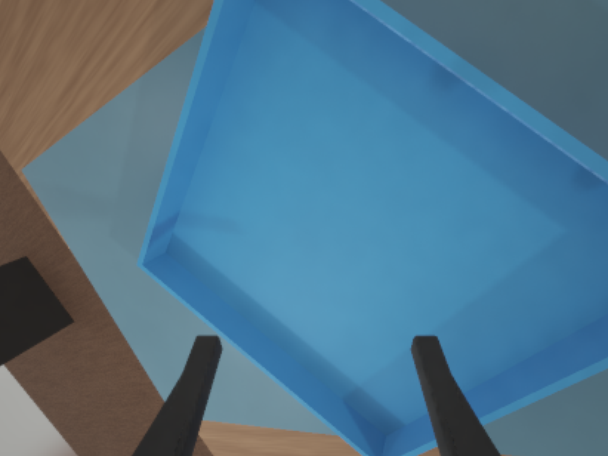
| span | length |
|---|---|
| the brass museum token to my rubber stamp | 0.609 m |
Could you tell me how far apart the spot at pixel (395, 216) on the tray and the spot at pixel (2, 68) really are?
0.31 m
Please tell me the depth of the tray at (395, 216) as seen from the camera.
0.159 m
